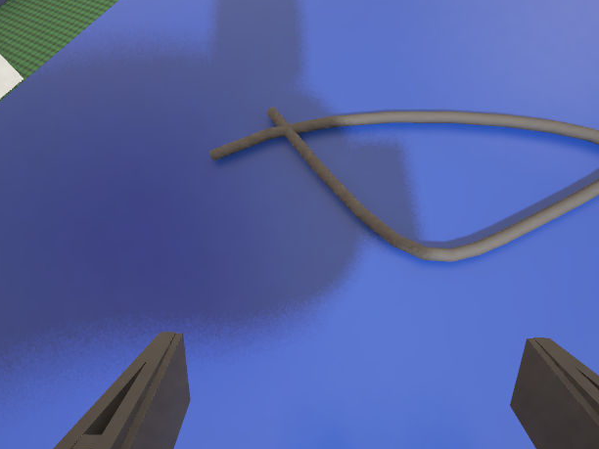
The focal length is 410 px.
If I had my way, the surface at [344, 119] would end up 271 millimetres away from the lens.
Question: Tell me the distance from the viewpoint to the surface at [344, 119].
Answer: 213 millimetres

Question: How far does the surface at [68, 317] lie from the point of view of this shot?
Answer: 191 millimetres

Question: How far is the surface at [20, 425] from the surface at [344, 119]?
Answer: 202 millimetres

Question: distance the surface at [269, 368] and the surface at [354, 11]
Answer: 226 millimetres

